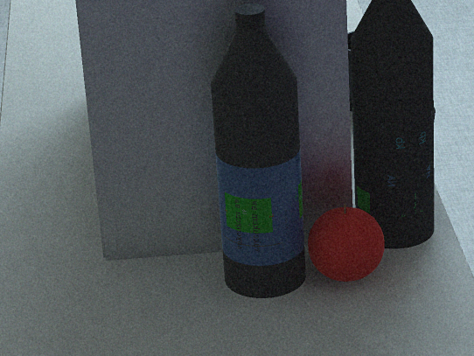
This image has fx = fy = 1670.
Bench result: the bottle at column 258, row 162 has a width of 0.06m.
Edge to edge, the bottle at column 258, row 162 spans 0.06m.
